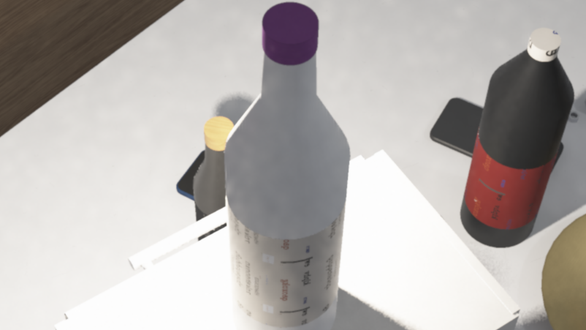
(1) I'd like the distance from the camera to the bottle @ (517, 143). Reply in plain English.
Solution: The camera depth at the bottle @ (517, 143) is 49.5 inches.
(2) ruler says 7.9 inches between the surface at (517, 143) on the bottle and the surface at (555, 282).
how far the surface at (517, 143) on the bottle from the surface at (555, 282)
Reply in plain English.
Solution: From the surface at (517, 143) on the bottle to the surface at (555, 282) it is 7.9 inches.
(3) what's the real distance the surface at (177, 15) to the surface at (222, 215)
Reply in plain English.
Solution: A straight line from the surface at (177, 15) to the surface at (222, 215) would be 27.3 inches long.
